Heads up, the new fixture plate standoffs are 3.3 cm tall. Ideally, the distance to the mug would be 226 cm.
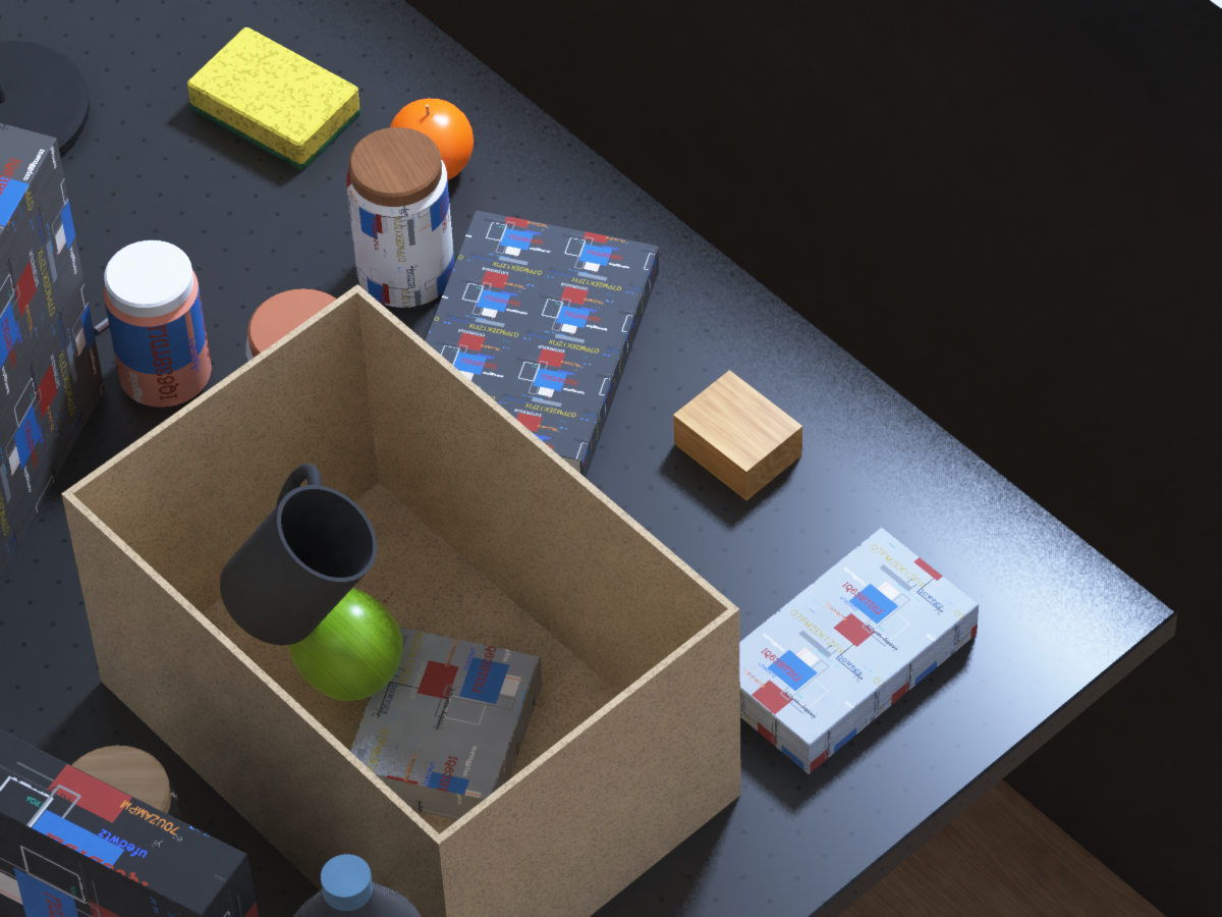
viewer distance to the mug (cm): 288
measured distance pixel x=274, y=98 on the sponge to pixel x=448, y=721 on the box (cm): 60
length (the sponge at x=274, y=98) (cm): 12
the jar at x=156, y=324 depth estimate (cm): 315
